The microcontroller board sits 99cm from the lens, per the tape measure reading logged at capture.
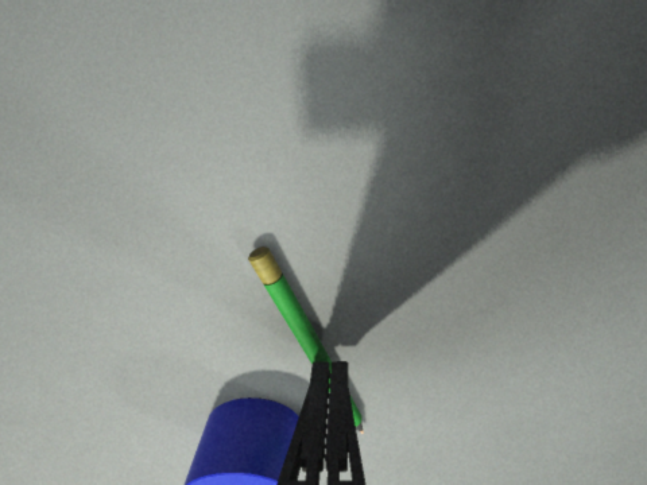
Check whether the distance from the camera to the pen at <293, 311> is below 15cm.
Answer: yes
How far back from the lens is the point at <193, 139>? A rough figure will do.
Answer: Its depth is about 10cm.
